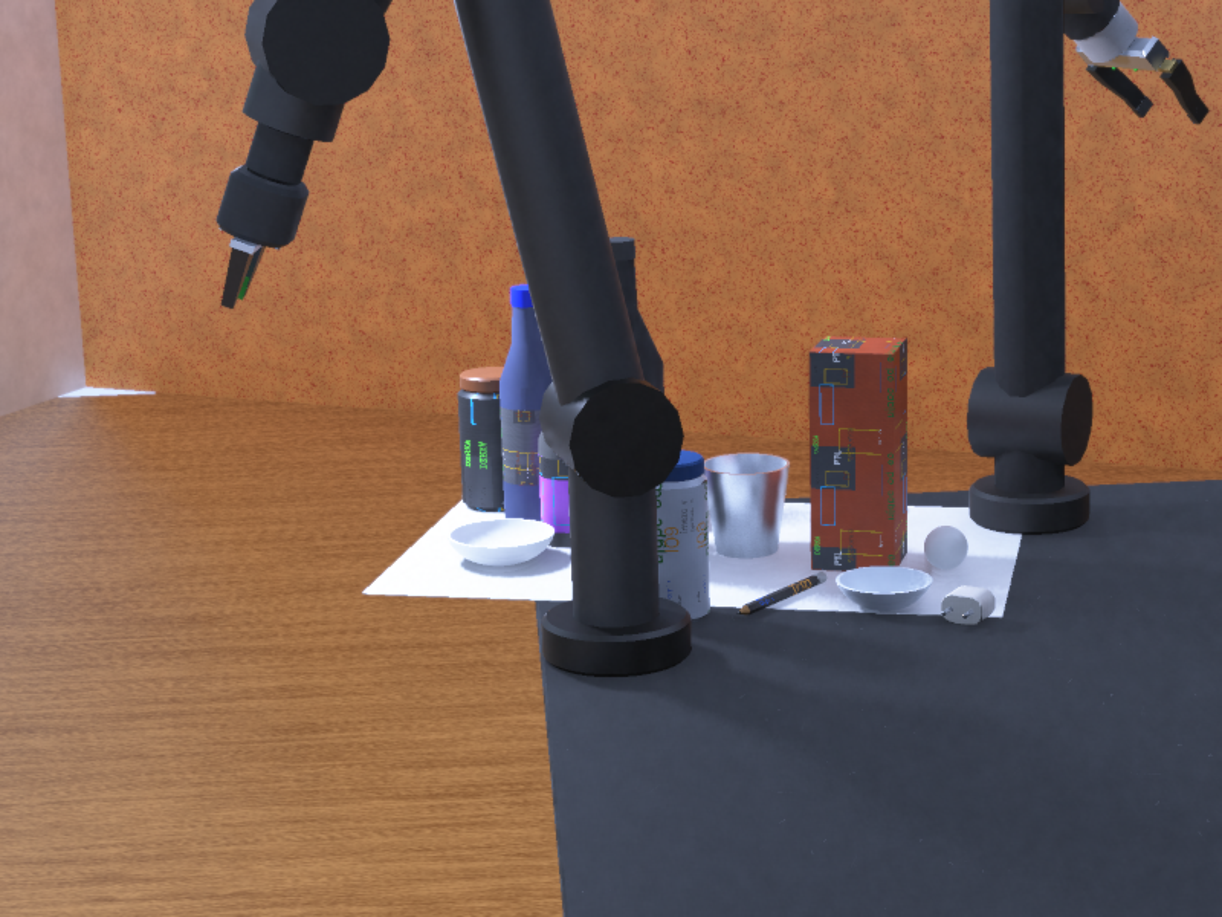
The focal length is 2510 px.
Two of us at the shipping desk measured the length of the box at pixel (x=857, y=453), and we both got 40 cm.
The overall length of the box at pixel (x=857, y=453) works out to 40 cm.
